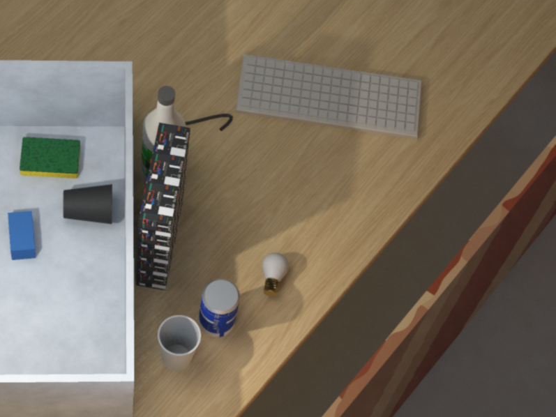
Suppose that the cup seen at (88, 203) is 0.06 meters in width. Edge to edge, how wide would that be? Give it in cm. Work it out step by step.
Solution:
Physical size = 6.0 cm (your figure)
Answer: 6.0 cm
